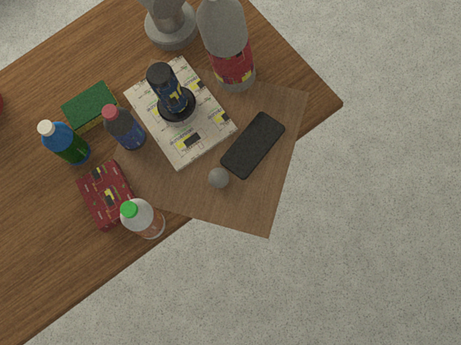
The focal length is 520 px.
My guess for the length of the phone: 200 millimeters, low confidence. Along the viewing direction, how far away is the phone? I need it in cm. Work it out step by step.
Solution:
True size ≈ 14.5 cm
Edge pixels: (231, 171), (273, 119)
Apparent size = √((273 - 231)² + (171 - 119)²) = 67 px
Distance = focal length · true size / apparent size = 520 · 14.5 / 67 = 112.5 cm
